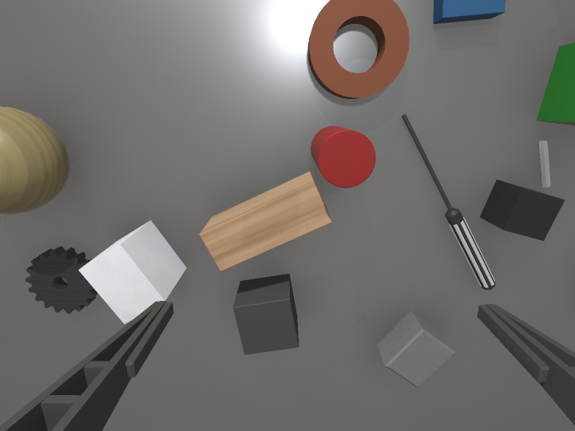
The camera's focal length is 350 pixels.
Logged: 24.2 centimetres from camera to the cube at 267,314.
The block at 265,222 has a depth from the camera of 22.2 centimetres.
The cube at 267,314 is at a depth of 24.2 centimetres.
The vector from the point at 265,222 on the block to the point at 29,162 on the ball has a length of 14.1 centimetres.
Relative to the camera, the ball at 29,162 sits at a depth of 20 centimetres.
